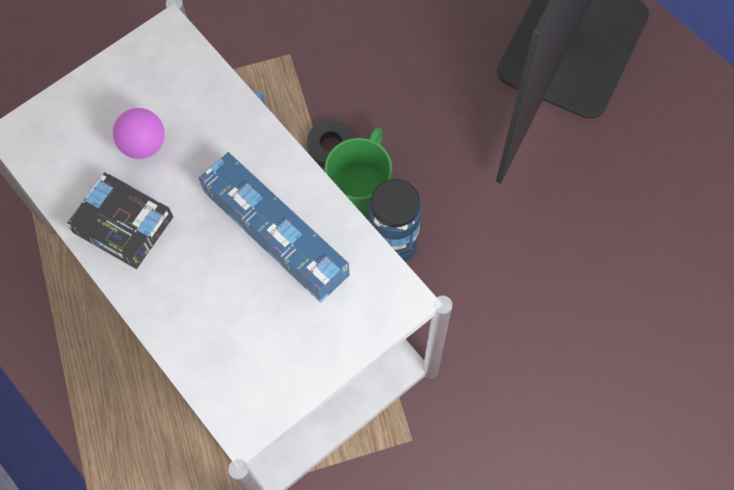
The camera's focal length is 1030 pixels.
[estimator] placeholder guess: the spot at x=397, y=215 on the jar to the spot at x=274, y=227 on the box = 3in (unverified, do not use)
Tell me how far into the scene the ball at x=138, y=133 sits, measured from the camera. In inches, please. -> 44.2
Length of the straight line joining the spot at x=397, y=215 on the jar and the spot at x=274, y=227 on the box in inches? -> 9.5
